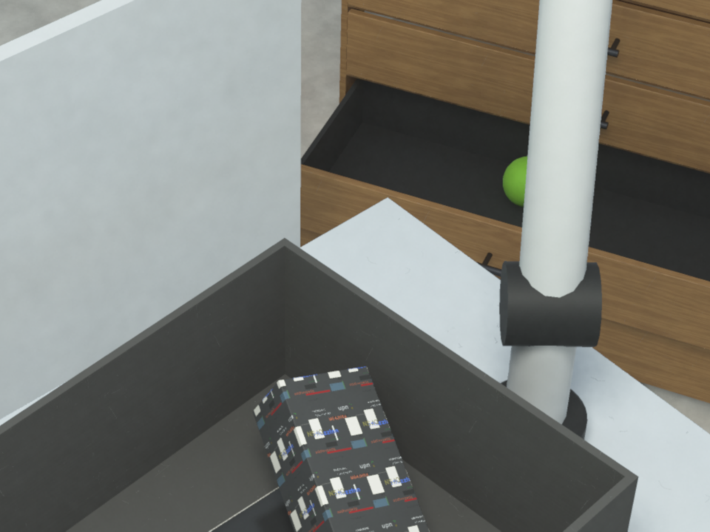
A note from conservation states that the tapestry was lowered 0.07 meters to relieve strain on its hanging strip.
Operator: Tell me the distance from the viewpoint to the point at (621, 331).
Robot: 2.6 meters
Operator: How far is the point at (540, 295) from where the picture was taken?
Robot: 1.54 meters
